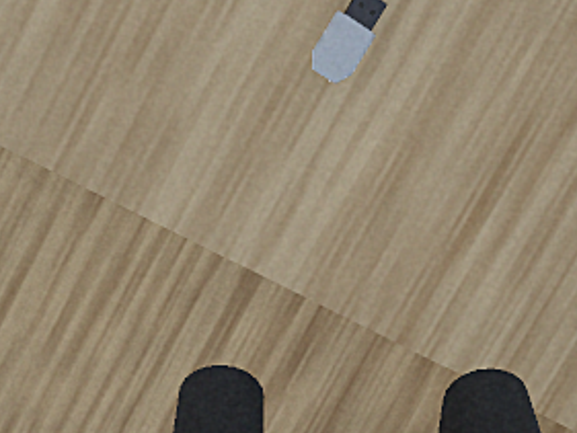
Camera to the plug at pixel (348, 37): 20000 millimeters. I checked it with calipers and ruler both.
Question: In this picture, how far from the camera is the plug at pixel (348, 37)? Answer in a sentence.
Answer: 20000 millimeters can't be right. It looks like about 338 millimeters.

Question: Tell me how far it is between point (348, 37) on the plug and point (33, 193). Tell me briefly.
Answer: 133 millimeters or so.

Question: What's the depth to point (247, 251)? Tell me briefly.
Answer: 360 millimeters, roughly.

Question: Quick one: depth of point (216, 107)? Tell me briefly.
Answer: 345 millimeters.

